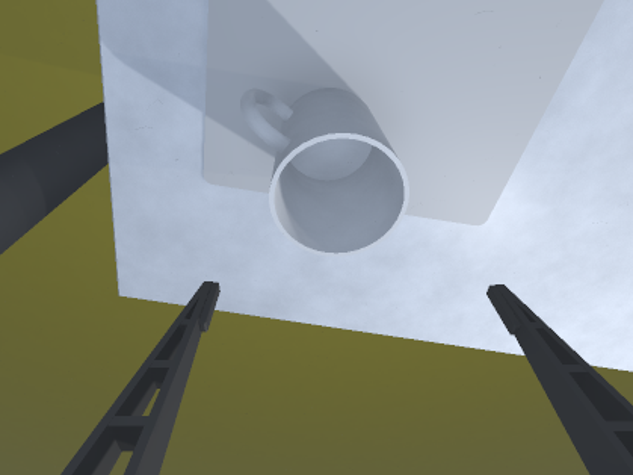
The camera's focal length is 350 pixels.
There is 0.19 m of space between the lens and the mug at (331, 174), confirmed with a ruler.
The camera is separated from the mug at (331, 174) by 0.19 m.
